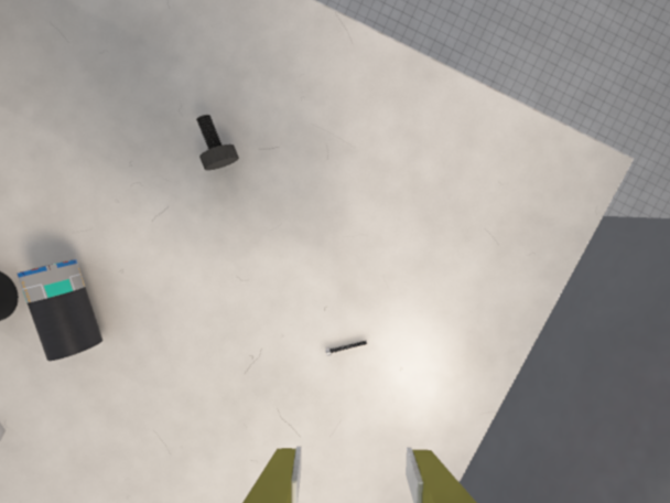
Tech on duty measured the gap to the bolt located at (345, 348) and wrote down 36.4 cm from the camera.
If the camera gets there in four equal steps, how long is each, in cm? 9.1 cm
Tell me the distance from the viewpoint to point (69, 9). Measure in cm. 32.8 cm
